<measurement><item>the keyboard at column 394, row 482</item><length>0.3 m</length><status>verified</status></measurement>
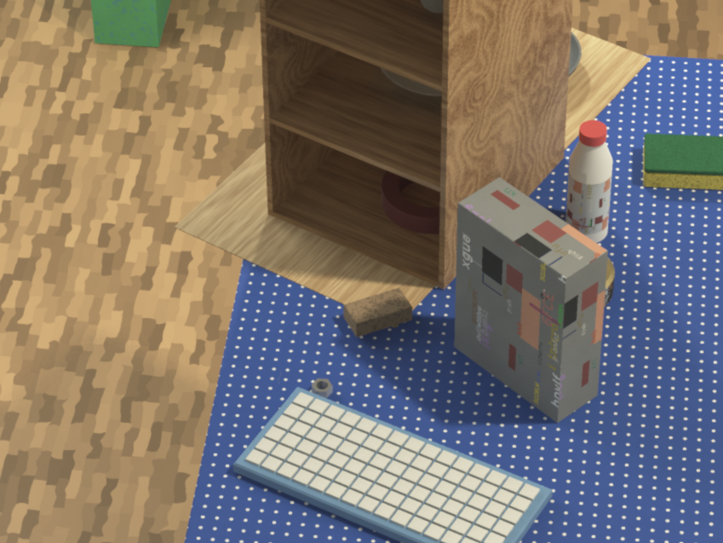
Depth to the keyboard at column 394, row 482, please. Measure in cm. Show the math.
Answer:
True size ≈ 30.0 cm (given)
Edges: (265, 426), (524, 535)
Size in the image = √((524 − 265)² + (535 − 426)²) = 281 px
Focal length ≈ 2790 px
Depth = focal length × true size ÷ size in the image = 2790 × 30.0 ÷ 281 = 297.9 cm
